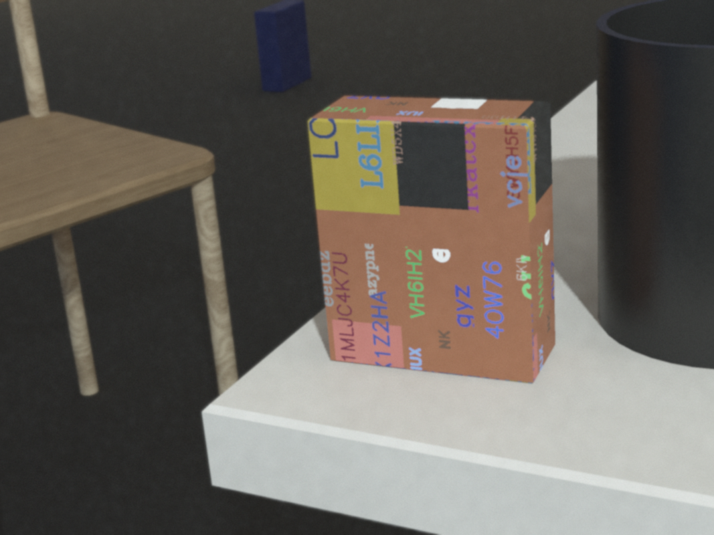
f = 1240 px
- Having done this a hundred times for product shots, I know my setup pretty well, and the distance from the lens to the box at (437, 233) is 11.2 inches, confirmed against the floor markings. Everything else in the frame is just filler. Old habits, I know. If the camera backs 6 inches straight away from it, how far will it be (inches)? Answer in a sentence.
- That would be 17.2 inches.
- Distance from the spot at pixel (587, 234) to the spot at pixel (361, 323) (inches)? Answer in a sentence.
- As the crow flies, the spot at pixel (361, 323) to the spot at pixel (587, 234) is 4.1 inches.
